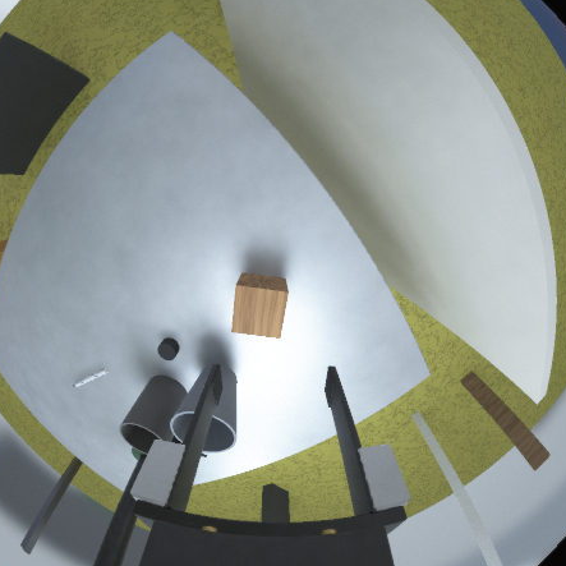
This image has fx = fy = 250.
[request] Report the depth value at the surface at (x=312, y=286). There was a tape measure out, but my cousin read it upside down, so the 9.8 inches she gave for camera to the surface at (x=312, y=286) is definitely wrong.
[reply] 12 inches
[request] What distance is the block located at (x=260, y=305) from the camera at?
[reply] 9.9 inches
